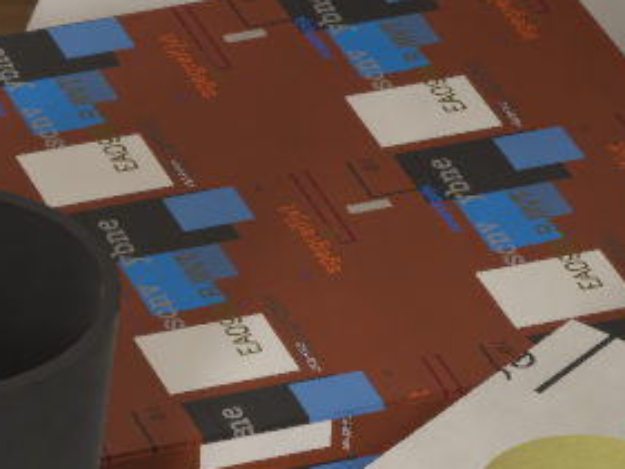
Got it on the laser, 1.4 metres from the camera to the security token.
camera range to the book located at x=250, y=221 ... 1.281 metres
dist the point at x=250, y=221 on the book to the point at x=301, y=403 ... 0.066 metres
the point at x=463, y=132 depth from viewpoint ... 1.312 metres
